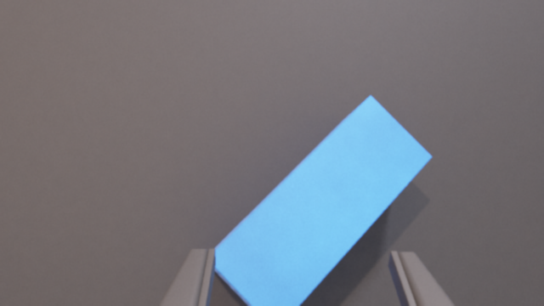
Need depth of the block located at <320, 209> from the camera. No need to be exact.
24 cm
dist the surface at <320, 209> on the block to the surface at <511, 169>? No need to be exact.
16 cm
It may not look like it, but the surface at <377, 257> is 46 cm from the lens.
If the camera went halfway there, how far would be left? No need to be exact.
23 cm
